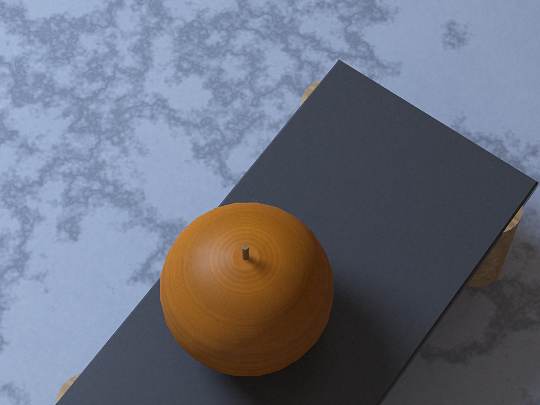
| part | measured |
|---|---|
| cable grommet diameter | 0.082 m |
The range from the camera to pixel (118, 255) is 0.69 m.
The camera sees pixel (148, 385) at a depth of 0.6 m.
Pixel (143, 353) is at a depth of 0.6 m.
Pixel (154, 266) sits 0.69 m from the camera.
